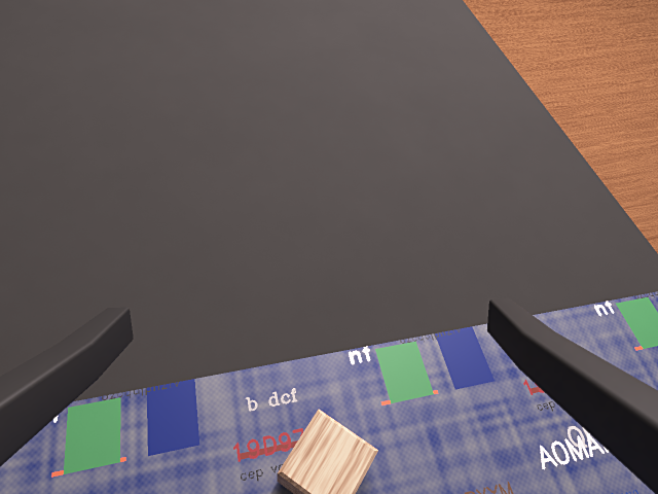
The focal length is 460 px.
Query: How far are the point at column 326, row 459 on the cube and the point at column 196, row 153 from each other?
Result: 21.9 centimeters
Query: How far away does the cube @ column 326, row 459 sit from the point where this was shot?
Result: 19.2 centimeters
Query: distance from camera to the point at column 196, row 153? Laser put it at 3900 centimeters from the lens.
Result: It looks closer to 31.9 centimeters, so I'd double-check that 3900 centimeters.
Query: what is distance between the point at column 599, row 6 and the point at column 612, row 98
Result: 69.5 centimeters
